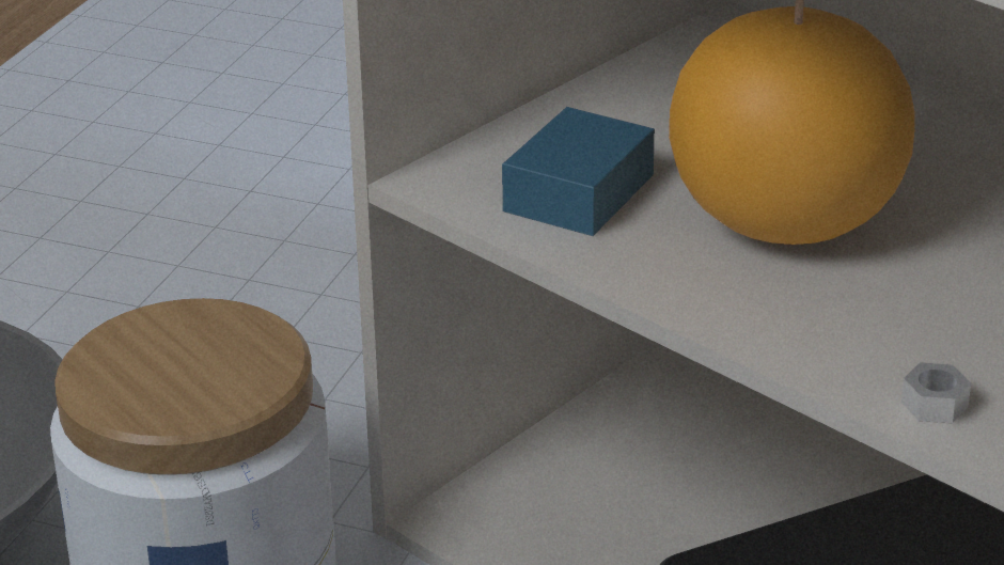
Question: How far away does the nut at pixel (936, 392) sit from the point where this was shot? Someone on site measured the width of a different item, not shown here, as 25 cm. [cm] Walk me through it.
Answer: Actual span ≈ 1.8 cm
Endpoints: (903, 390), (969, 395)
Span in the image = √((969 - 903)² + (395 - 390)²) = 66 px
Focal length ≈ 2080 px
Distance from the camera = focal length × actual span / span in the image = 2080 × 1.8 / 66 = 56.7 cm
